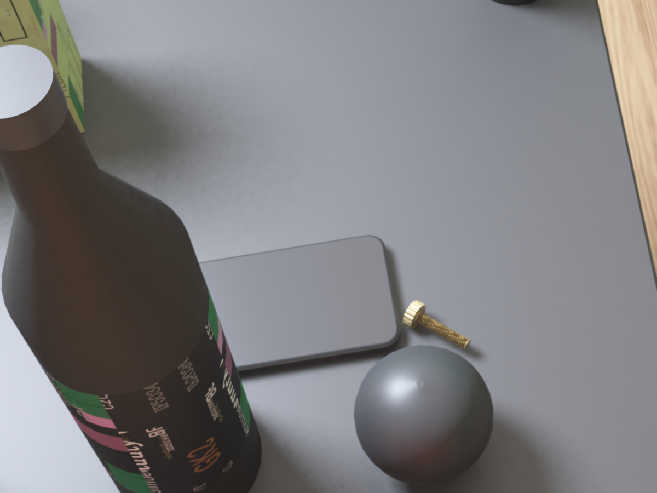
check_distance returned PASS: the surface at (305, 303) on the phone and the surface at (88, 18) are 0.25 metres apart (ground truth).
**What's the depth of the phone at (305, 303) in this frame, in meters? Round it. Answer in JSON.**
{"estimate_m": 0.68}

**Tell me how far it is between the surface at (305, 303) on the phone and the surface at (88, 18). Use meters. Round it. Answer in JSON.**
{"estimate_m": 0.25}

